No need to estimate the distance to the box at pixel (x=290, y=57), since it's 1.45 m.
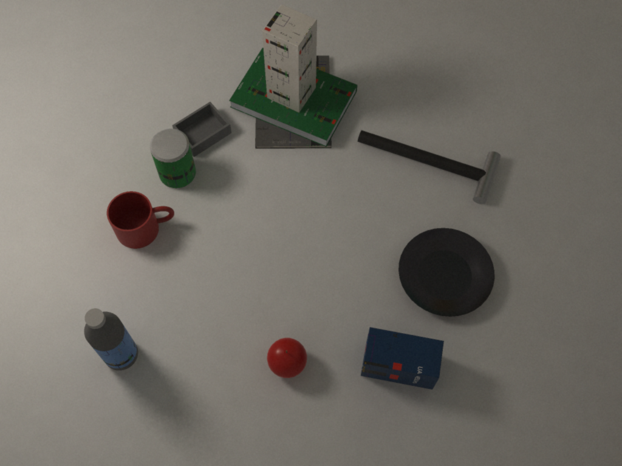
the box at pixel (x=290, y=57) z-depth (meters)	1.45
